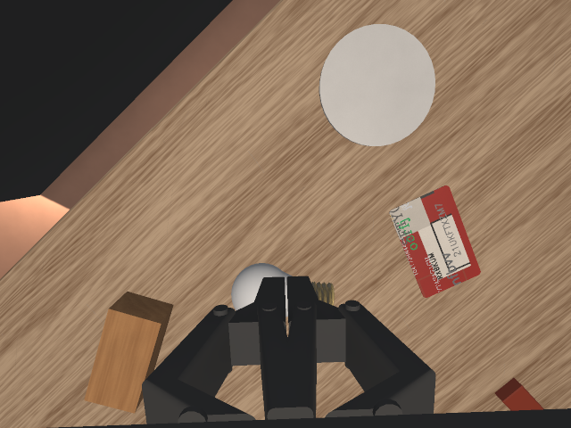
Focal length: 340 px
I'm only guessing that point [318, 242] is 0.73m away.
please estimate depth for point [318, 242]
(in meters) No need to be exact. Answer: 0.29m
